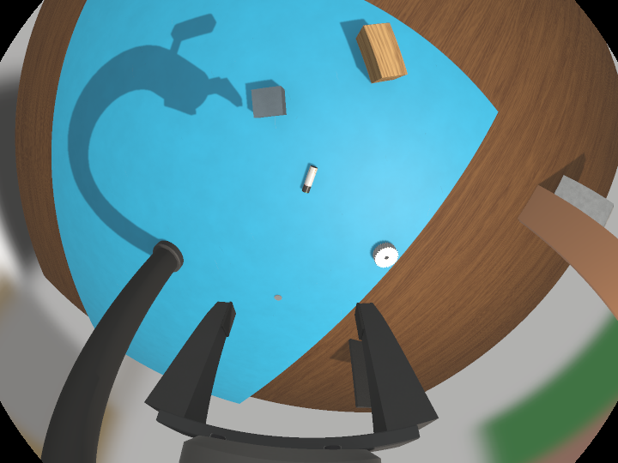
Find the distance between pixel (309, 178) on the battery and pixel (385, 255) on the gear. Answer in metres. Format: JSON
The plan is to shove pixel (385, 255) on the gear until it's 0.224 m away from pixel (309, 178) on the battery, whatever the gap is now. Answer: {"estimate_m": 0.232}
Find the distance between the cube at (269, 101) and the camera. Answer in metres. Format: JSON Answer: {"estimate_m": 0.289}
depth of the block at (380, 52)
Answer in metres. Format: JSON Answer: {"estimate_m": 0.23}
